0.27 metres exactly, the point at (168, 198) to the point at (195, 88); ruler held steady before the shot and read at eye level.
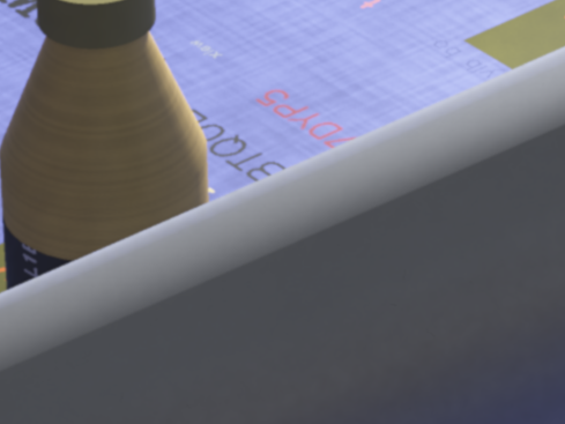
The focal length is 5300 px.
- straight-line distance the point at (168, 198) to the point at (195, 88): 0.27 metres.
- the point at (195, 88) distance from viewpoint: 1.59 metres.
